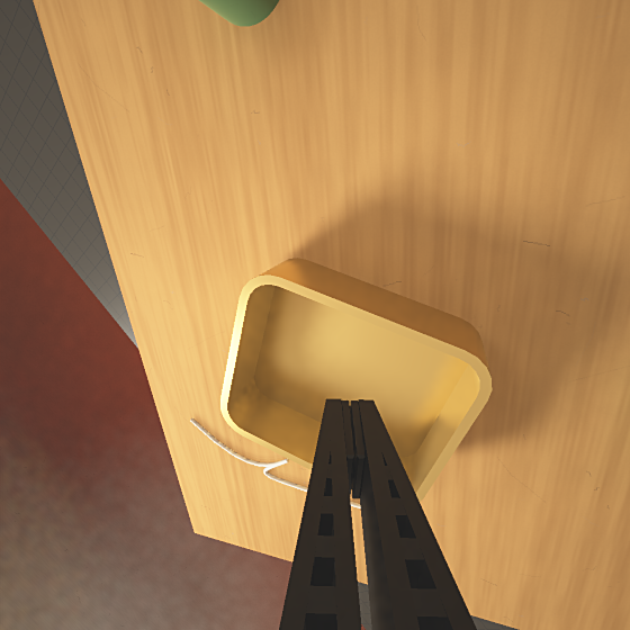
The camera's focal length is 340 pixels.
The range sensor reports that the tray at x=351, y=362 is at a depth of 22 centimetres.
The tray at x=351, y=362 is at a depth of 22 centimetres.
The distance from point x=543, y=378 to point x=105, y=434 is 62.3 centimetres.
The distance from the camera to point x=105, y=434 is 56.2 centimetres.
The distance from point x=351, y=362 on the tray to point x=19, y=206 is 74.4 centimetres.
